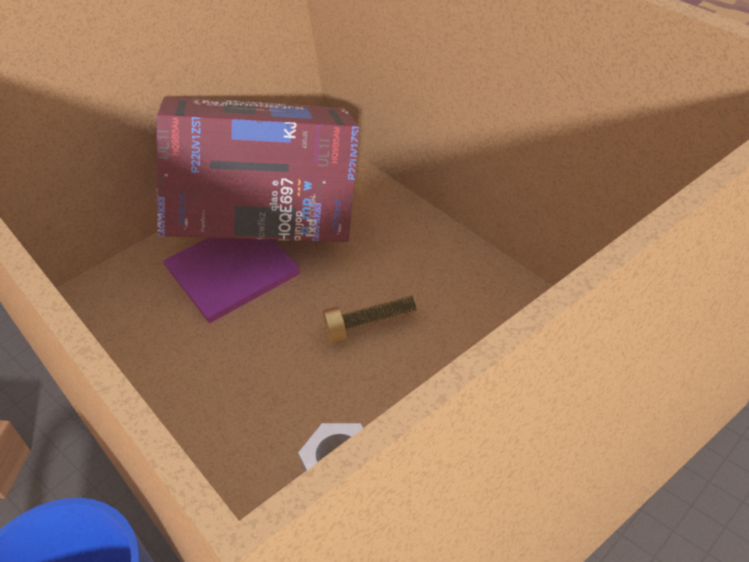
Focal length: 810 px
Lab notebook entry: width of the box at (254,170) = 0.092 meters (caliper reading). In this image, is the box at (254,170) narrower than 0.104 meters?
yes

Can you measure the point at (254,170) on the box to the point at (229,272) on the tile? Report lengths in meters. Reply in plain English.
Straight-line distance, the point at (254,170) on the box to the point at (229,272) on the tile: 0.06 meters.

